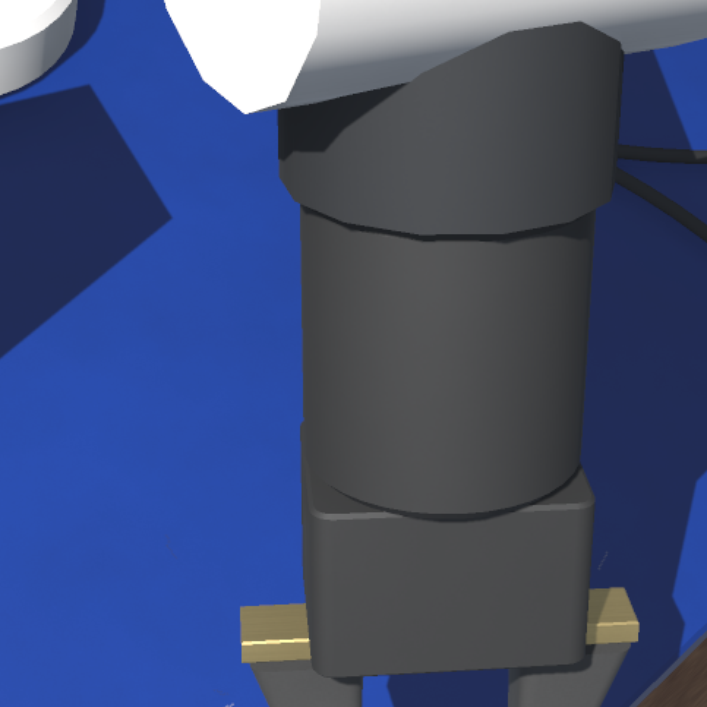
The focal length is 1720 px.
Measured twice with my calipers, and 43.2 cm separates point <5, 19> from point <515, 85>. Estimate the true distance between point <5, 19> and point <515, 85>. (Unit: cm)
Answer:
I'll go with the given 43.2 cm.
